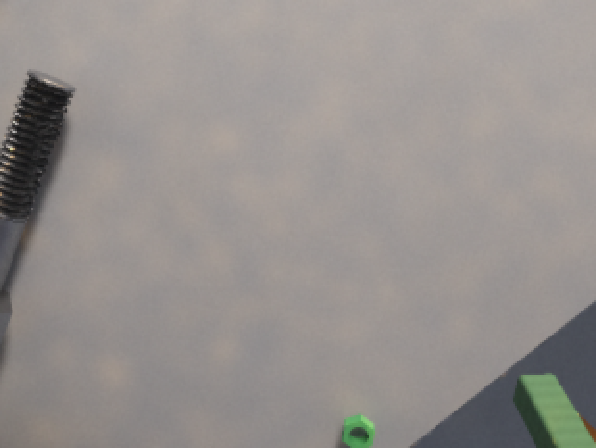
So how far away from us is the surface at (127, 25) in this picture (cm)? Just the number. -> 21
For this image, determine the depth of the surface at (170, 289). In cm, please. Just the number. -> 22.5
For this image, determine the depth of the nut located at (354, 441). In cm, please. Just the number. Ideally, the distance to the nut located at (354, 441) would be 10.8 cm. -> 23
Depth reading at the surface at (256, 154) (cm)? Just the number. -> 21.7
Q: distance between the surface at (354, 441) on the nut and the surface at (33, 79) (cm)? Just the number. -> 15.5
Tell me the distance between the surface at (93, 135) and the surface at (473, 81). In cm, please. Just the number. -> 12
